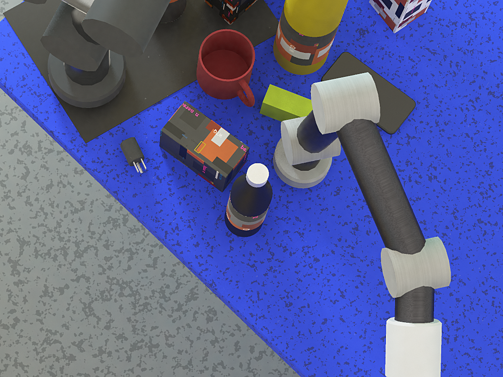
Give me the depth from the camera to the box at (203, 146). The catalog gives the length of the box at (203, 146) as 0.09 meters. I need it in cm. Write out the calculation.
Real size: about 9.0 cm (as stated)
Edges: (168, 120), (238, 172)
Apparent size = sqrt((238 - 168)^2 + (172 - 120)^2) = 87 px
Focal length: about 1450 px
Distance = focal length * real size / apparent size = 1450 * 9.0 / 87 = 150.0 cm
